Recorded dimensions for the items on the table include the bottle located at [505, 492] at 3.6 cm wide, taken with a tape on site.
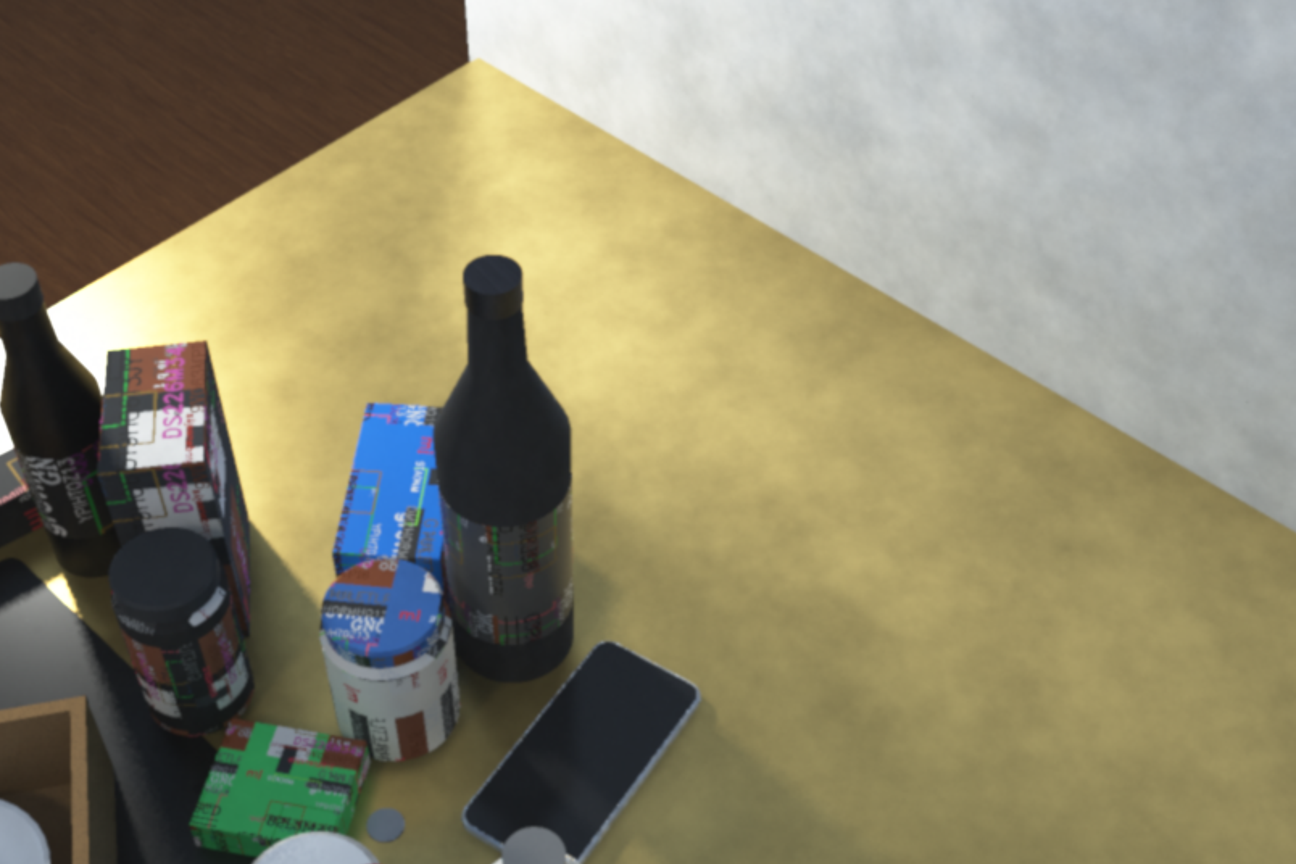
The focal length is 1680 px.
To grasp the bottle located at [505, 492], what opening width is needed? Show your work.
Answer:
Physical span: about 3.6 cm (from the question)
No estimate is needed, so the answer is 3.6 cm.
